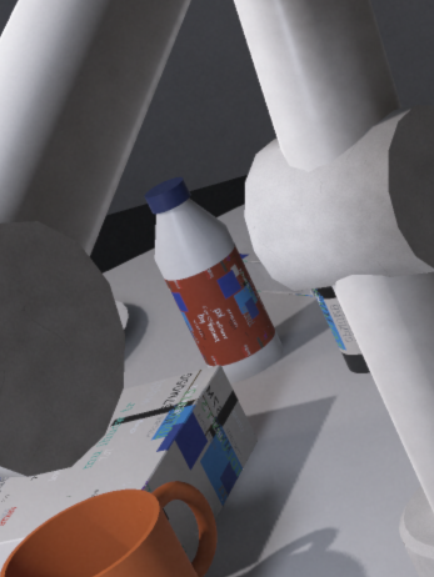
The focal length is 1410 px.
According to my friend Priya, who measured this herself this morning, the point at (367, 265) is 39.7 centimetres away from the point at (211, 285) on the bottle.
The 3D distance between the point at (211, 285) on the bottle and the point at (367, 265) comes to 39.7 centimetres.
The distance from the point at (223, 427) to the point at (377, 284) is 28.9 centimetres.
